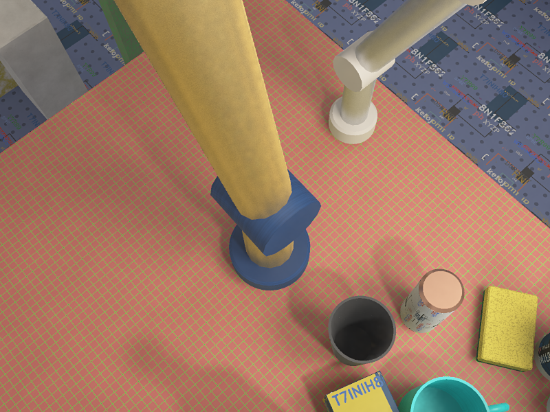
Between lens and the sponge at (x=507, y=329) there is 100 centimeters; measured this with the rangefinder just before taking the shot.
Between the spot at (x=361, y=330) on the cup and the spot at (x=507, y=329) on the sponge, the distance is 24.1 centimeters.
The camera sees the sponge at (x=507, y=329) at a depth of 100 centimeters.
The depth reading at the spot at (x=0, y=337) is 104.5 centimeters.
